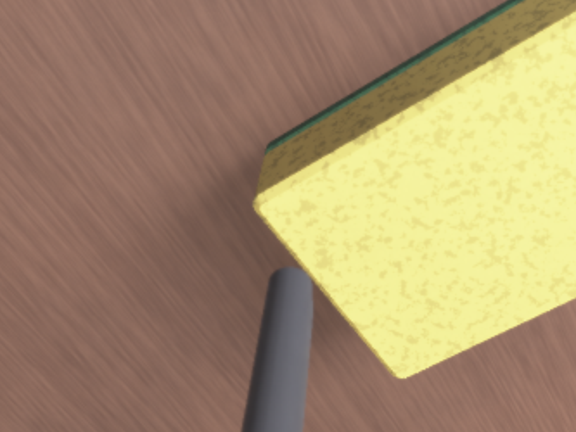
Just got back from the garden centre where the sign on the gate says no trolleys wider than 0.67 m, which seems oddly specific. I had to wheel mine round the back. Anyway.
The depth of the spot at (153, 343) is 0.25 m.
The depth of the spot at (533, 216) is 0.18 m.
